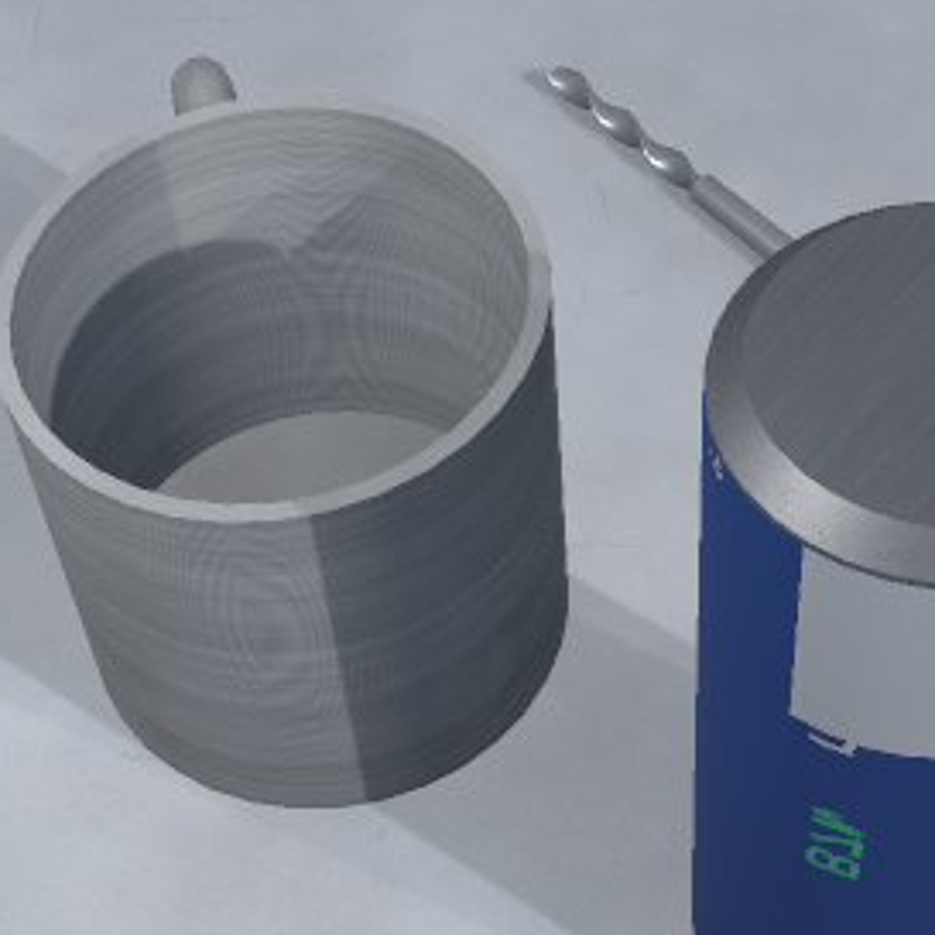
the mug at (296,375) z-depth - 0.42 metres.
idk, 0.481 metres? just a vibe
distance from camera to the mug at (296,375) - 0.42 metres.
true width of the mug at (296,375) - 0.077 metres.
